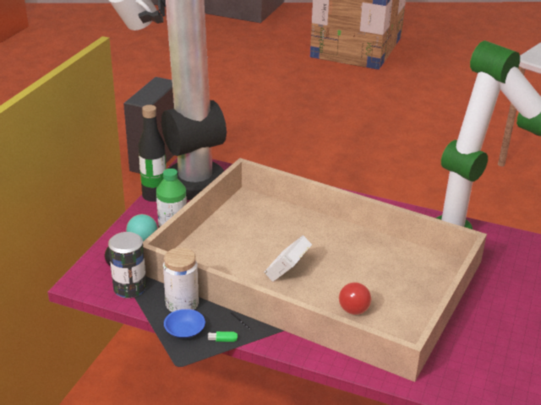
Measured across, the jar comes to 0.2 ft.
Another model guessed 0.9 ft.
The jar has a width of 0.2 ft.
